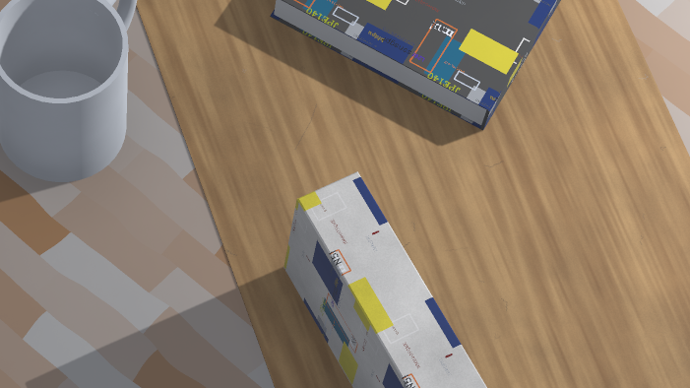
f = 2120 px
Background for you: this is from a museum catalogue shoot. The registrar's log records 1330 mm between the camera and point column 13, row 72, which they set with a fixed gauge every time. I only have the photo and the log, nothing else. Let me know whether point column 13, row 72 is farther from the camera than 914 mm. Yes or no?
Yes.
